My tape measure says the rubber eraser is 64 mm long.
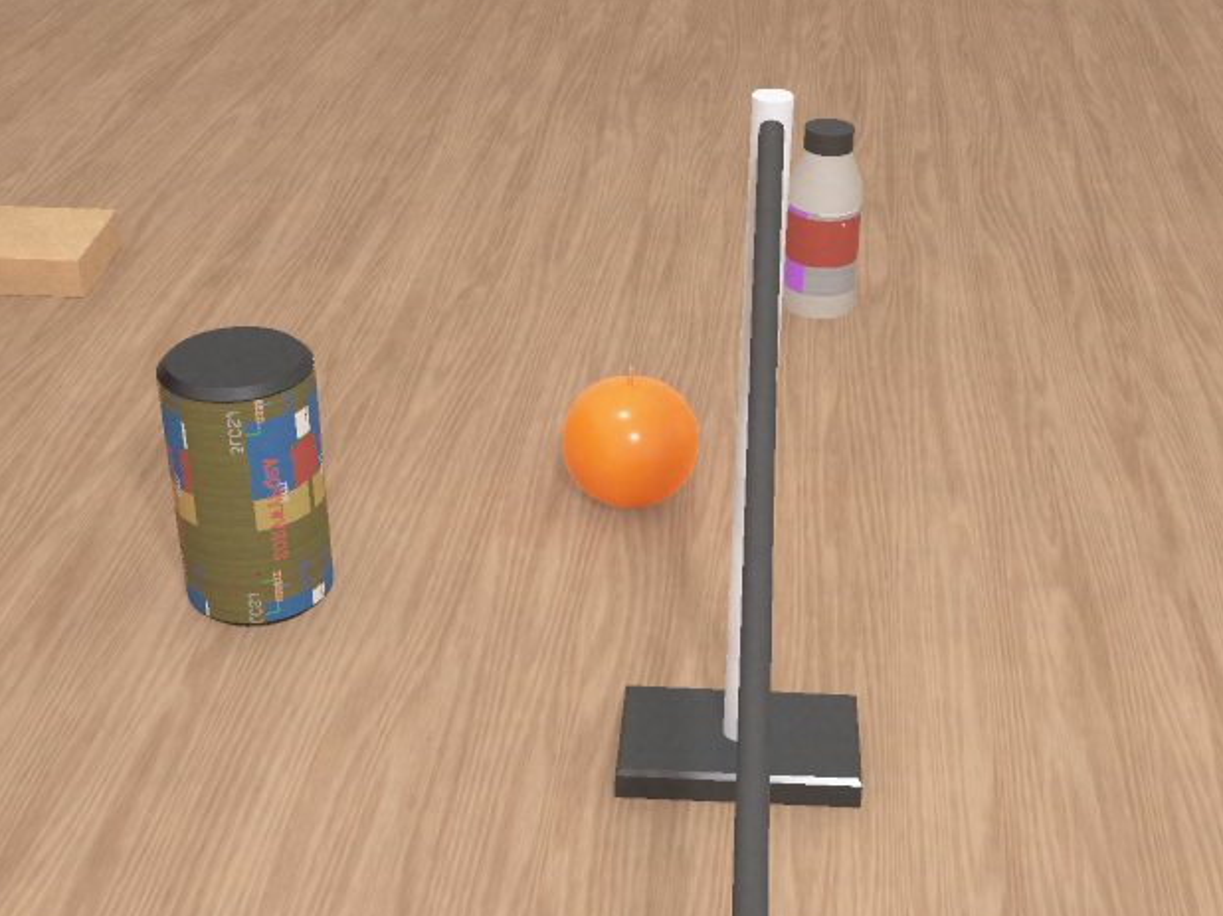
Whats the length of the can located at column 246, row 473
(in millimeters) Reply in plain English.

133 mm, roughly.

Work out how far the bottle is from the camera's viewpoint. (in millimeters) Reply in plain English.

About 1057 mm.

